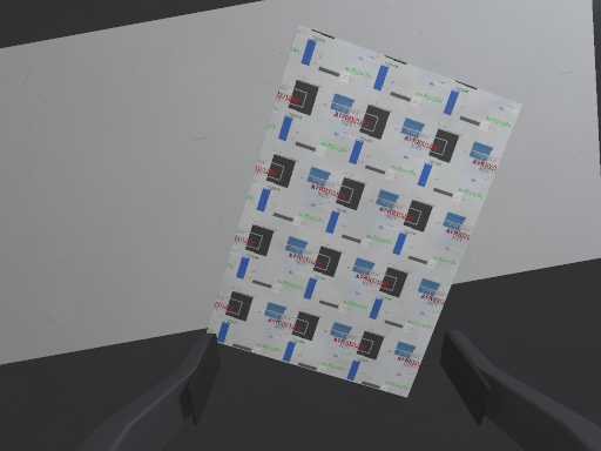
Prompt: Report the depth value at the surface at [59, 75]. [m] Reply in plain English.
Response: That's 0.227 m.

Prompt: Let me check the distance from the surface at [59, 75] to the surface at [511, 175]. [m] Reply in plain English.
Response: 0.41 m

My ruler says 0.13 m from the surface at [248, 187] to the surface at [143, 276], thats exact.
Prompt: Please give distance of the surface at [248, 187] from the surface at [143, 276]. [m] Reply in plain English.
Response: Straight line: 0.13 m.

